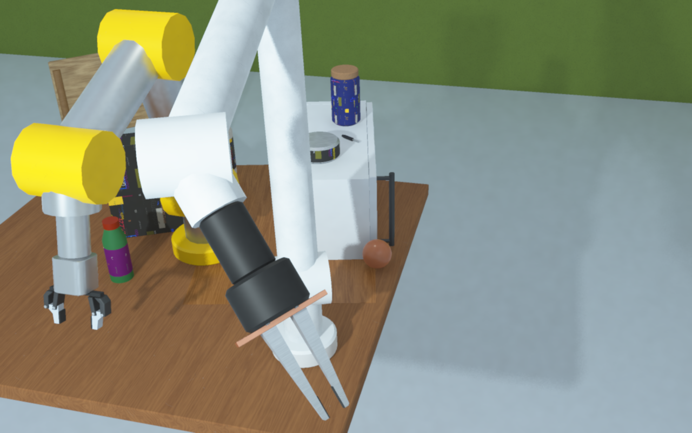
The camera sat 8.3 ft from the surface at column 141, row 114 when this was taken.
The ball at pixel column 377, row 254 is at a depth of 4 ft.
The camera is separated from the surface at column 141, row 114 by 8.3 ft.
